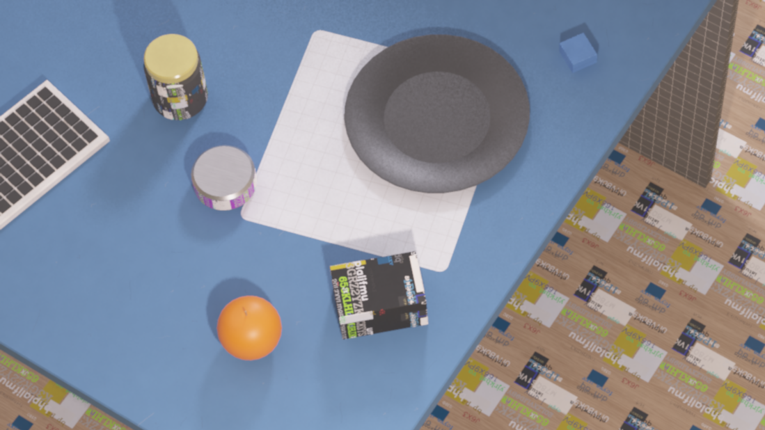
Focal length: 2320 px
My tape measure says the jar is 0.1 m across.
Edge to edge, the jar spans 0.1 m.
